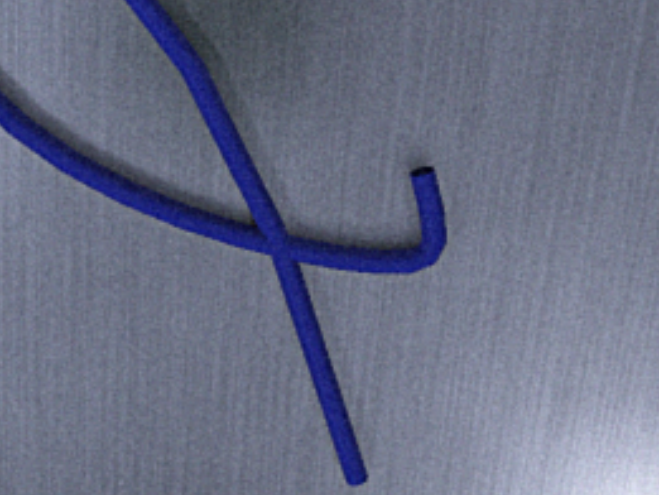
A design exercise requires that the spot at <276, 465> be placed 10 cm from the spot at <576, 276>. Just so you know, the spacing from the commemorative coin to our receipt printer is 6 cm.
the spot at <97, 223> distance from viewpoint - 24 cm.
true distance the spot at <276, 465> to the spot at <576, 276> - 8 cm.
